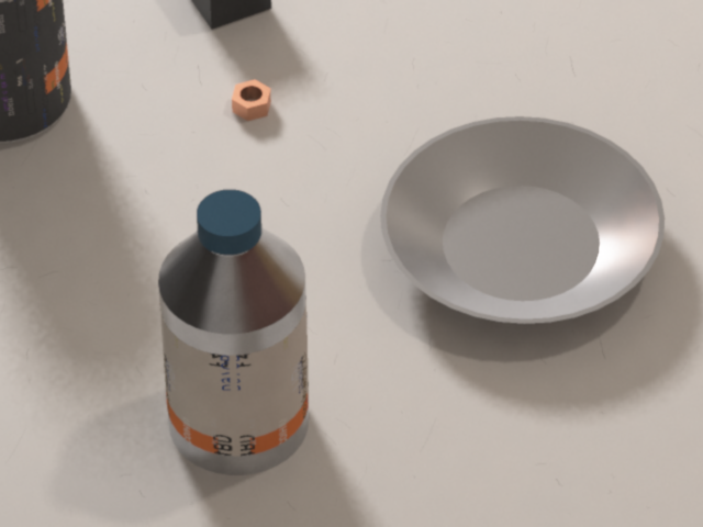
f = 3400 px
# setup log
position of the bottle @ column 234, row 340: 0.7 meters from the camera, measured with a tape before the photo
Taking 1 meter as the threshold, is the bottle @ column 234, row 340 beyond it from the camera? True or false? False
